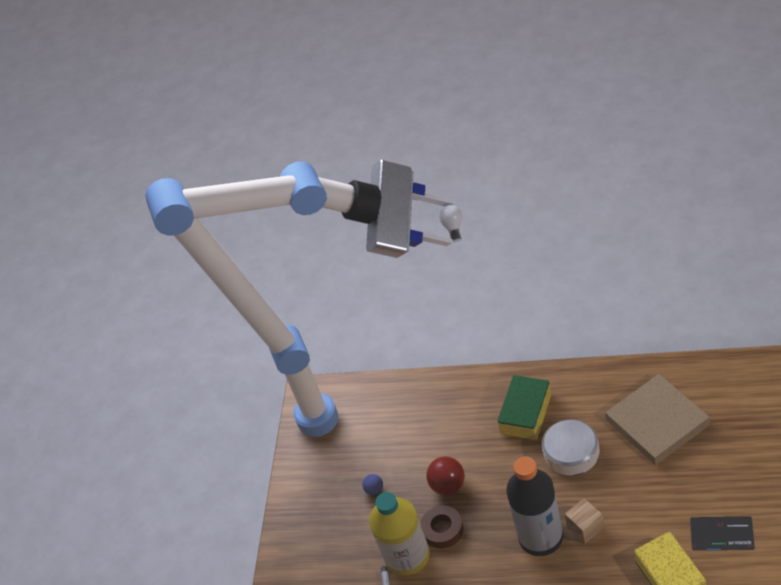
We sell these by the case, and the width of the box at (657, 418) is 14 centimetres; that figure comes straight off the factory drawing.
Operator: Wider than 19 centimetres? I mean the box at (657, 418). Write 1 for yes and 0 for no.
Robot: 0
